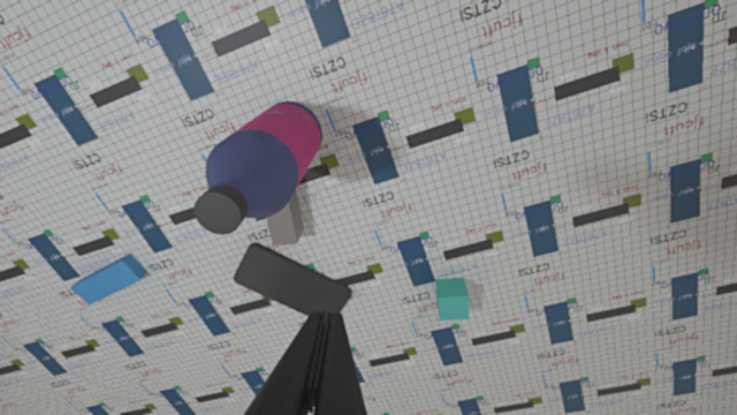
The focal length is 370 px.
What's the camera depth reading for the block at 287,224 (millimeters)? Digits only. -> 416
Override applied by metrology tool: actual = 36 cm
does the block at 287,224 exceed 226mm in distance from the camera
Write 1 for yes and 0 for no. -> 1
